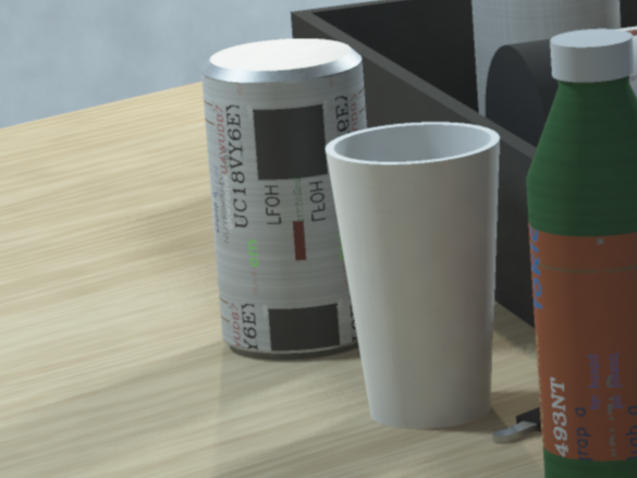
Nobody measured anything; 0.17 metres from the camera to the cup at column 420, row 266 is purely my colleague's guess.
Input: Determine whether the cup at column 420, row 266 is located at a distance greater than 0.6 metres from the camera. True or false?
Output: true
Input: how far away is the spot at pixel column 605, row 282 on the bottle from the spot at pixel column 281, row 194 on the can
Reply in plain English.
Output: Straight-line distance, the spot at pixel column 281, row 194 on the can to the spot at pixel column 605, row 282 on the bottle: 0.25 metres.
